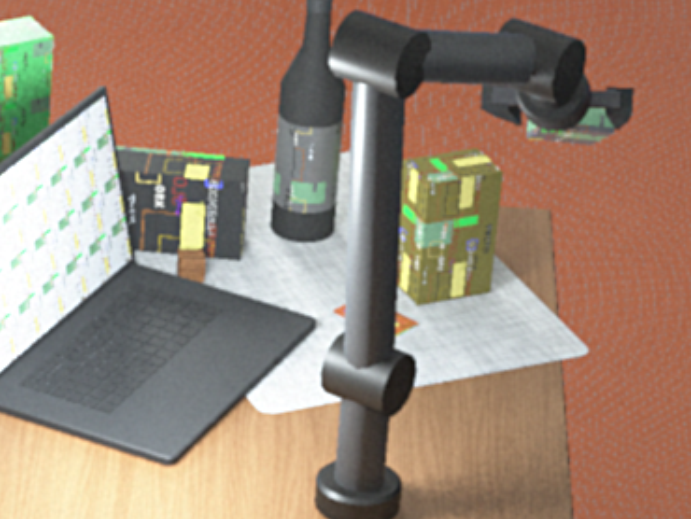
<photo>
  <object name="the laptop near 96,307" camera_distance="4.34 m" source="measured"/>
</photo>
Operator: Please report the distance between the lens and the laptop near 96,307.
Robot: 4.34 m
